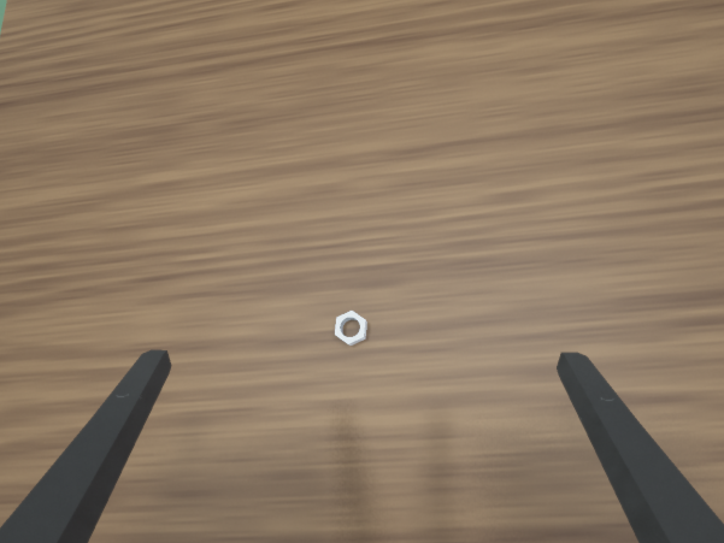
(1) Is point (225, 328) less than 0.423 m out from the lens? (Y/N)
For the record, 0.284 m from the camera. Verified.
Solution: Y.
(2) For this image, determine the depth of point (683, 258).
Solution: 0.261 m.
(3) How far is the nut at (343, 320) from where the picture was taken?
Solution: 0.27 m.
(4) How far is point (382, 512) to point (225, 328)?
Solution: 0.139 m.
